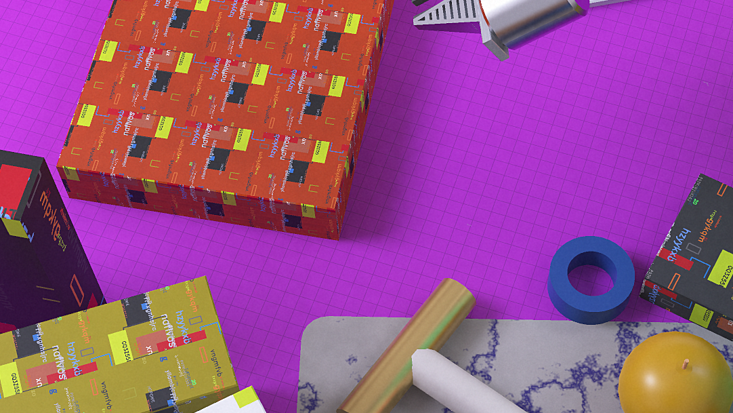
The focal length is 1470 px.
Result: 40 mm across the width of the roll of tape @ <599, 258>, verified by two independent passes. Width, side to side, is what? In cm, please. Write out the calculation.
True size ≈ 4.0 cm, as given
Answer: 4.0 cm
